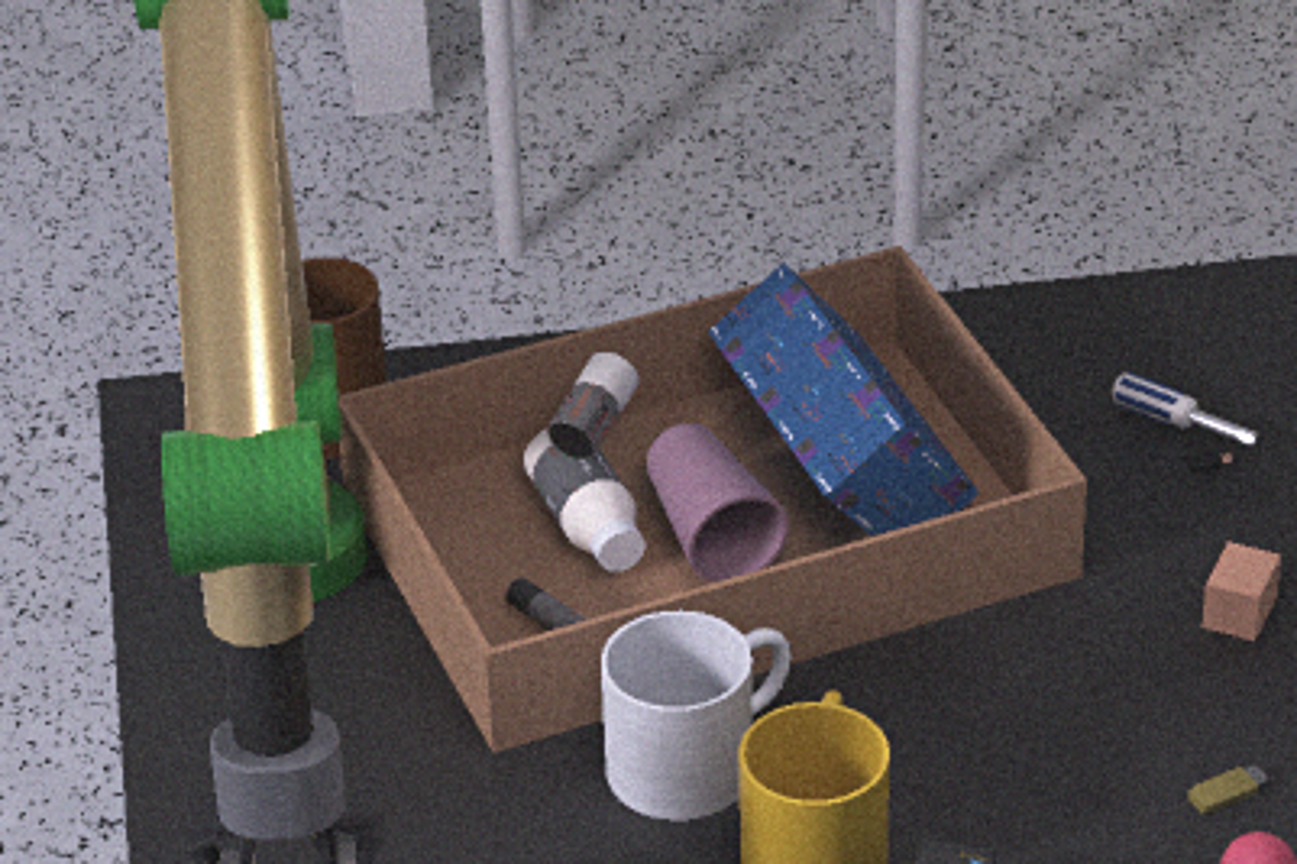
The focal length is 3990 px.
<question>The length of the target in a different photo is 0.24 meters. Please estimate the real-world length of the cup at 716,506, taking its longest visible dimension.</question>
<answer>About 0.1 meters</answer>
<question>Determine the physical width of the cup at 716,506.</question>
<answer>About 0.06 meters</answer>
